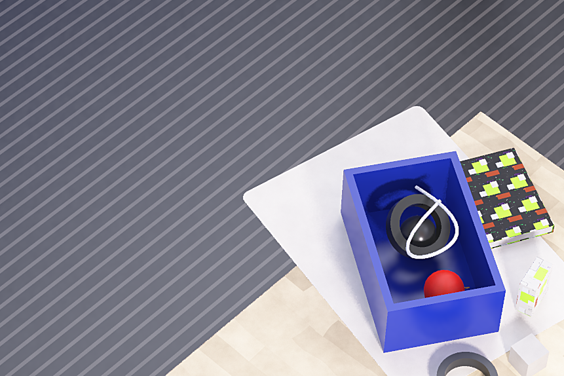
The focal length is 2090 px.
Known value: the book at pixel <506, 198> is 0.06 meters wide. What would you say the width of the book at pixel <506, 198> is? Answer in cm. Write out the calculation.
Real span = 6.0 cm (given)
There's nothing to calculate: the width is 6.0 cm.
